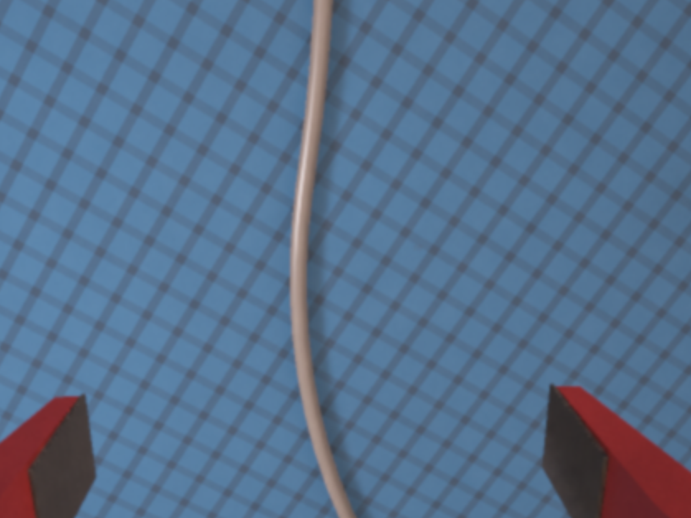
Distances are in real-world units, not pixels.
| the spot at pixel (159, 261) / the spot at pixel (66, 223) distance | 1.4 inches |
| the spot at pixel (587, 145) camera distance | 8.4 inches |
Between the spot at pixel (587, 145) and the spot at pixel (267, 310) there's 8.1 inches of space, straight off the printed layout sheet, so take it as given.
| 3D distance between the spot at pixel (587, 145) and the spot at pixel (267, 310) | 8.1 inches |
